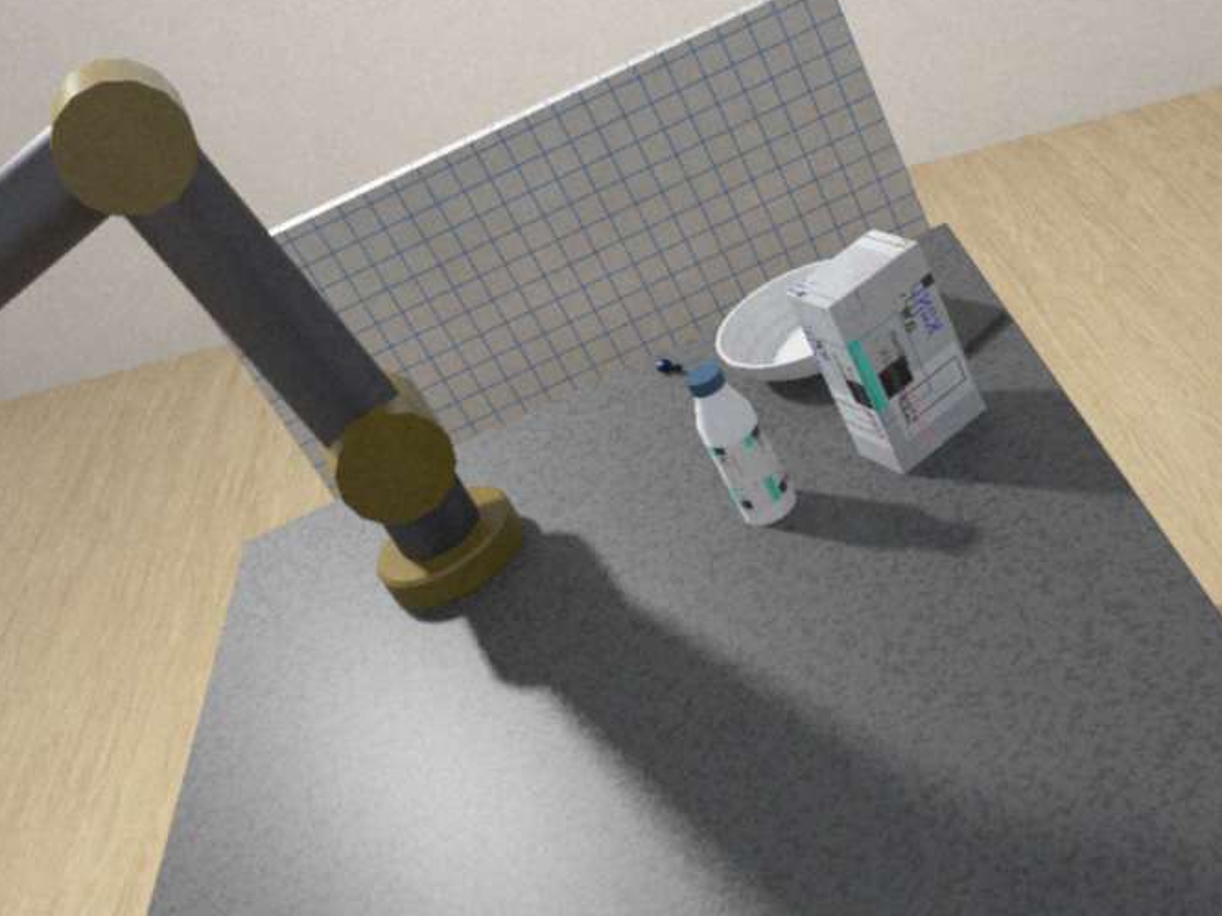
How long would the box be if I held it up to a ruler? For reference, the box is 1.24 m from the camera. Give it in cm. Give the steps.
Distance from the camera = 124.0 cm, as given
Edge pixels: (844, 251), (936, 448)
Span in the image = sqrt((936 - 844)^2 + (448 - 251)^2) = 217 px
Focal length ≈ 1530 px
Real span = distance from the camera * span in the image / focal length = 124.0 * 217 / 1530 = 17.6 cm
